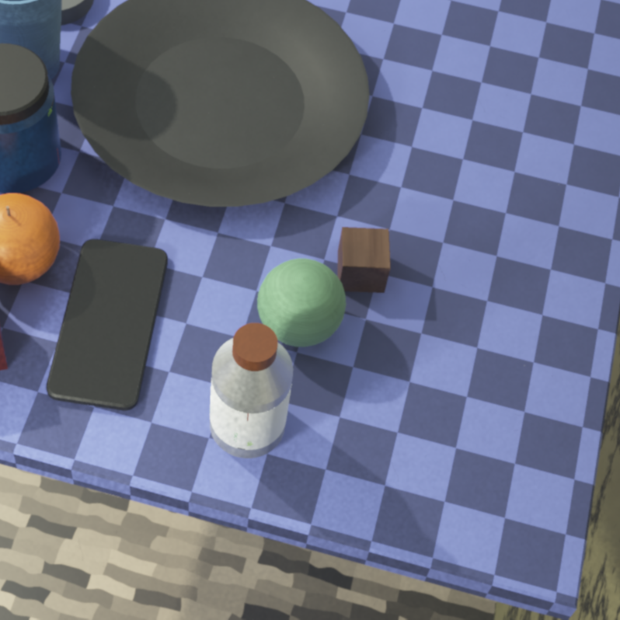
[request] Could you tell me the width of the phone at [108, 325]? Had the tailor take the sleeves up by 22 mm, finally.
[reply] 69 mm
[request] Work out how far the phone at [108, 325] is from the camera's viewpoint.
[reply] 1027 mm
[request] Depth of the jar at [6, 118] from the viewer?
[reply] 1015 mm
